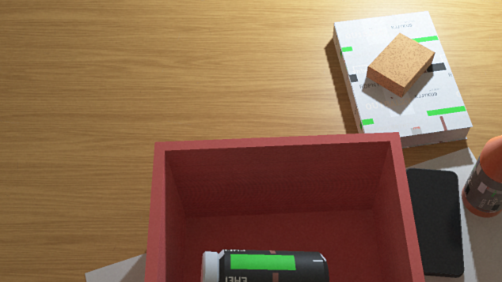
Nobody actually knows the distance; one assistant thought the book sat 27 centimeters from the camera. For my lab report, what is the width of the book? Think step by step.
Depth: about 88.2 cm
Edges: (349, 94), (449, 67)
Size in pixels = sqrt((449 - 349)^2 + (94 - 67)^2) = 104 px
Focal length: about 630 px
True size = depth * size in pixels / focal length = 88.2 * 104 / 630 = 14.6 cm
